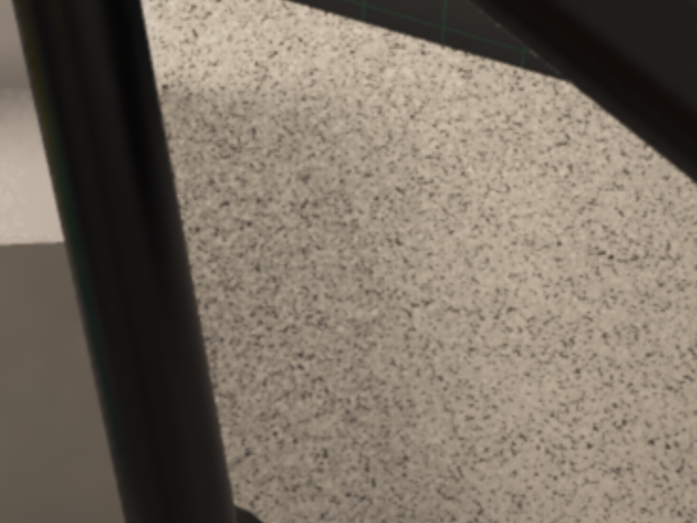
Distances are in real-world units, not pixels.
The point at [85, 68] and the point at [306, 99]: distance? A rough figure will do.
29in.
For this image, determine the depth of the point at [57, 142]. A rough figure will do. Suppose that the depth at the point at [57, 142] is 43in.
43in.
